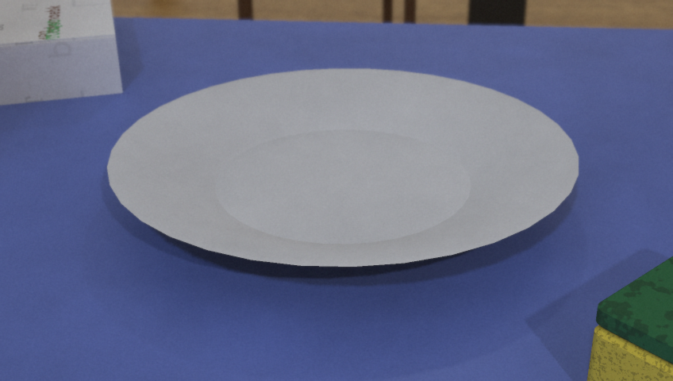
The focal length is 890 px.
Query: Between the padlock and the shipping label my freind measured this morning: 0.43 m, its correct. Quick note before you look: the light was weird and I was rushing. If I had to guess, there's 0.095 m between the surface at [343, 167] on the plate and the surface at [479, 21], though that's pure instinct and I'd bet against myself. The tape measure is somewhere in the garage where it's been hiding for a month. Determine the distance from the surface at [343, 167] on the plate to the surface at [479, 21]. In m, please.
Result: 2.681
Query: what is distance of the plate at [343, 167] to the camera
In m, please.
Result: 0.331
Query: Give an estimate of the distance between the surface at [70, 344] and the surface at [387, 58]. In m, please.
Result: 0.257
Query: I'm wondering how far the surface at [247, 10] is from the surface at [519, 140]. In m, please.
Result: 1.754
